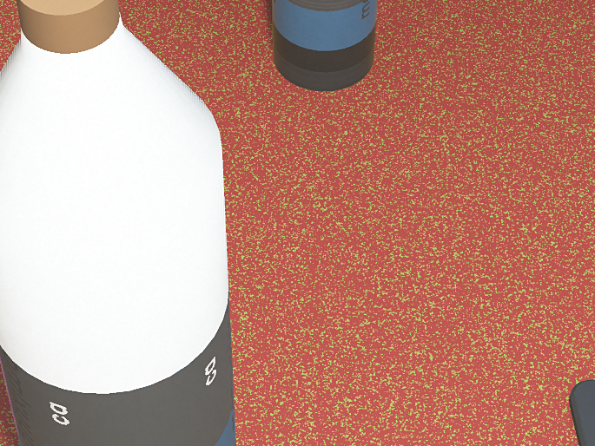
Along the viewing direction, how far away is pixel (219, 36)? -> About 90.6 cm
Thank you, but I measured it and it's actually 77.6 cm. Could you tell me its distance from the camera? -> 77.6 cm
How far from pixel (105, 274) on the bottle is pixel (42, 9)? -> About 8 cm
